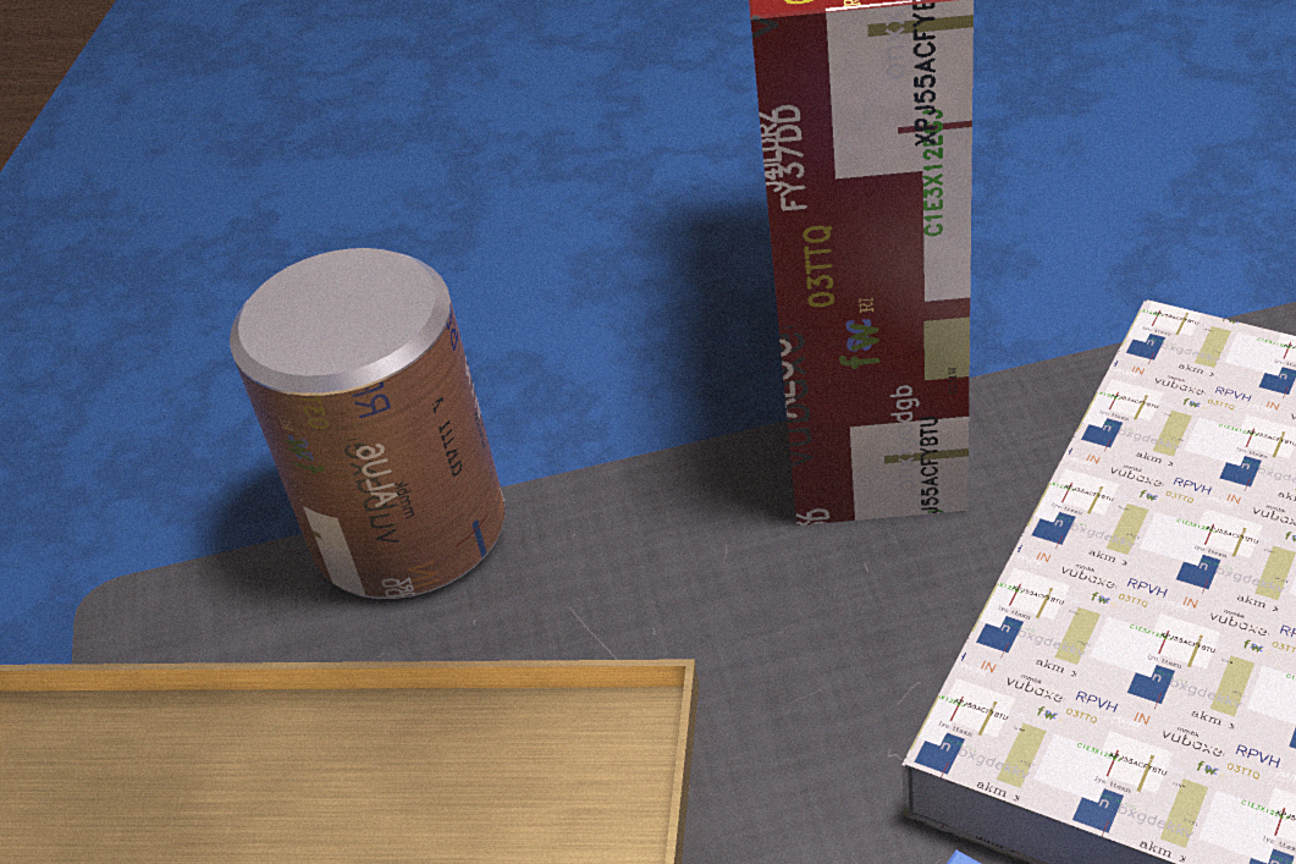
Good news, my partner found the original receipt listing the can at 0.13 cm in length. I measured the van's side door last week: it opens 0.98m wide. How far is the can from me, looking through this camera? Its depth is about 0.557m.
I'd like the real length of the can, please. It looks closer to 0.126m, so I'd double-check that 0.13 cm.
